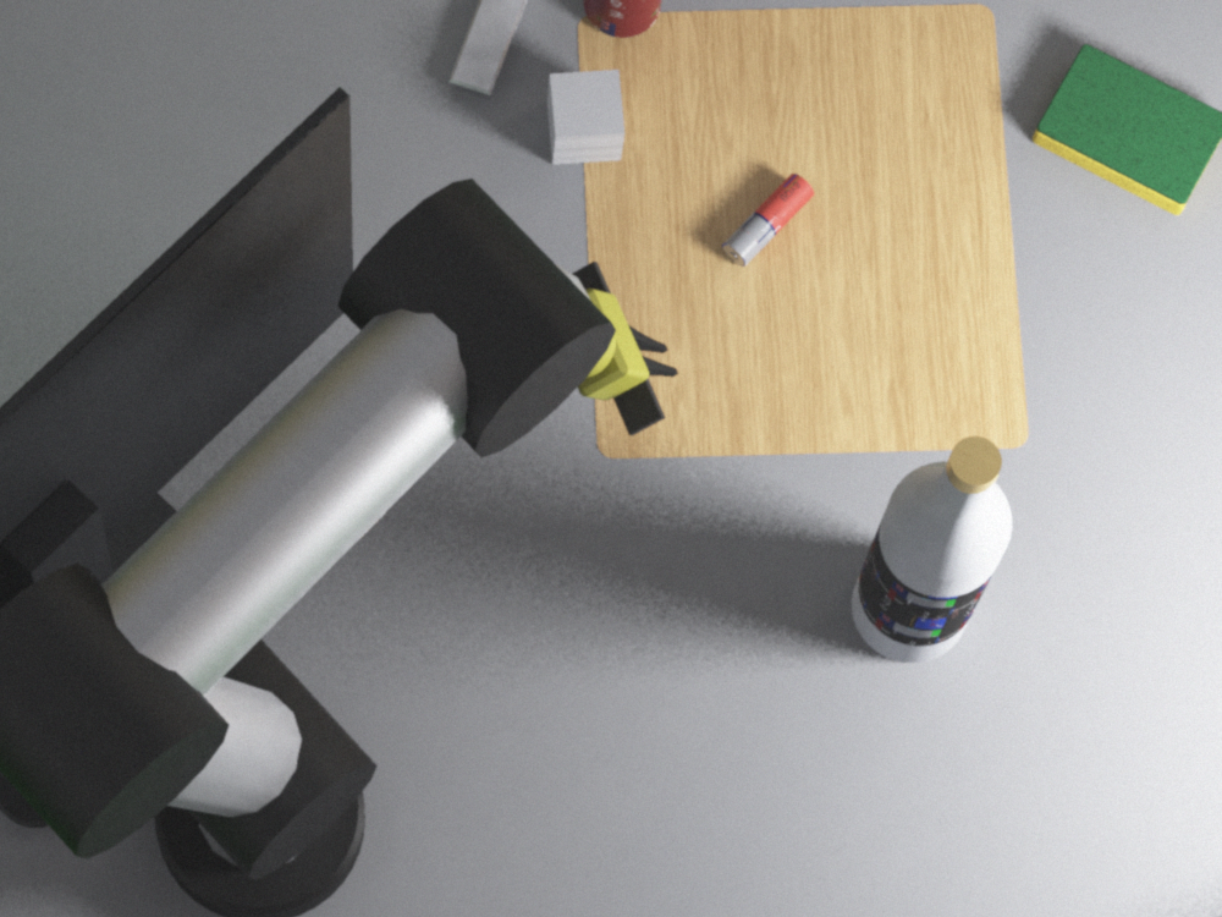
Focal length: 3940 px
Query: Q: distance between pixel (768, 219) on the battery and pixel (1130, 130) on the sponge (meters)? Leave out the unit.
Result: 0.25
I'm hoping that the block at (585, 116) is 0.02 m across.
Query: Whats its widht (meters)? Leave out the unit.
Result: 0.05
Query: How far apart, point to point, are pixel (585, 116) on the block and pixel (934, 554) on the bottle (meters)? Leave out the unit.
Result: 0.43
